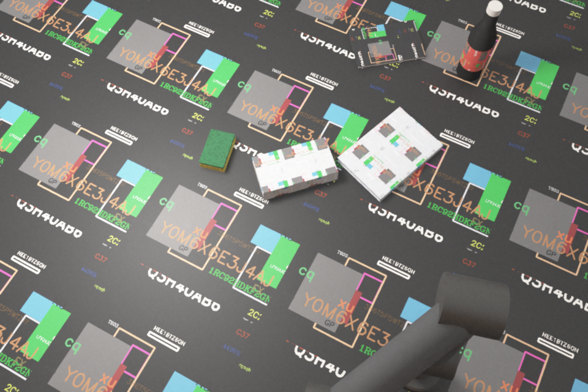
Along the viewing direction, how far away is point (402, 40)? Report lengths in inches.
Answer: 59.7
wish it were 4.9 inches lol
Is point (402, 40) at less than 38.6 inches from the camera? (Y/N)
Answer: N.
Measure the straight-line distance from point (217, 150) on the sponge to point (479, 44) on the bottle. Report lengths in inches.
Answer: 25
